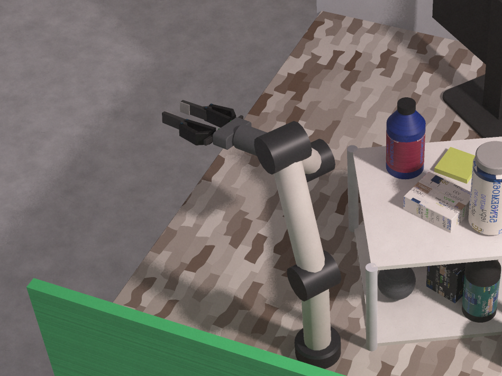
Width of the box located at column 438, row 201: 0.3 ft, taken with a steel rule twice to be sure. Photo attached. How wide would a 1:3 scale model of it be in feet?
0.1 ft
